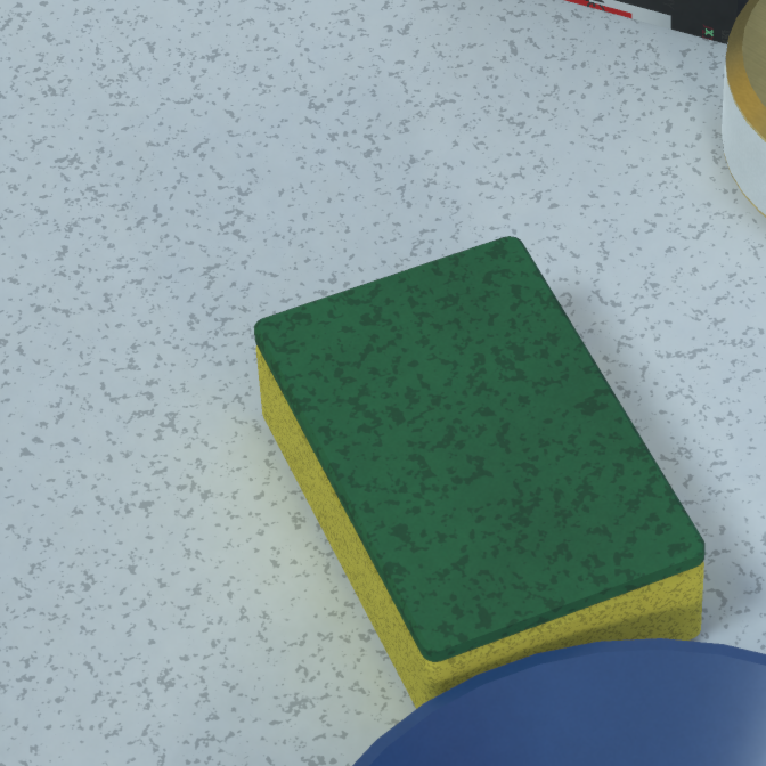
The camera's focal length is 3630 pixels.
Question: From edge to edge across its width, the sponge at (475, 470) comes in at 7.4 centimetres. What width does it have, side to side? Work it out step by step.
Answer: Real span = 7.4 cm (from the question)
There's nothing to calculate: the width is 7.4 cm.
